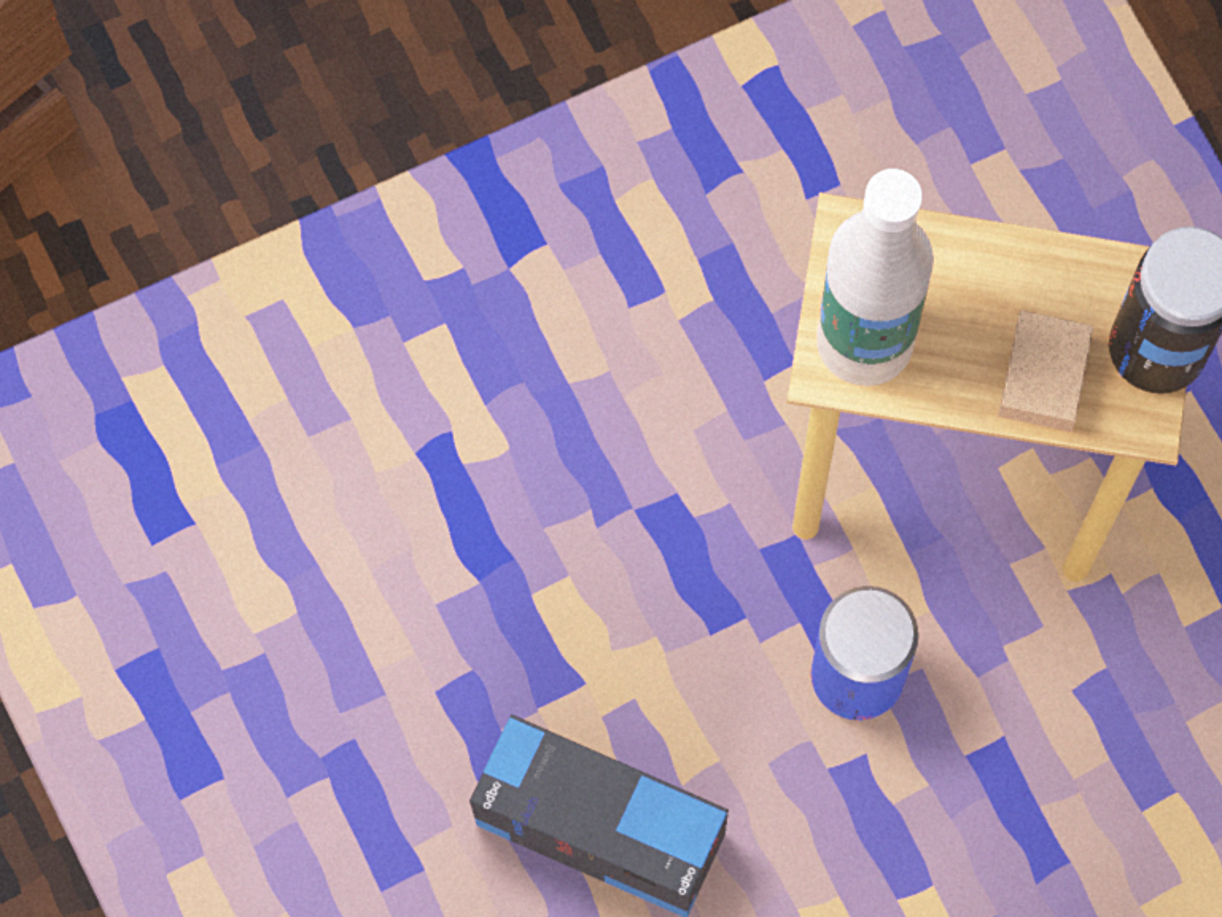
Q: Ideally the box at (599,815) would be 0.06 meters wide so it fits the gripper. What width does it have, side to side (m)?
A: 0.08
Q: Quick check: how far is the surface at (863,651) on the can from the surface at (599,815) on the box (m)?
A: 0.2
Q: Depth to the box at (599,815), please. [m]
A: 2.03
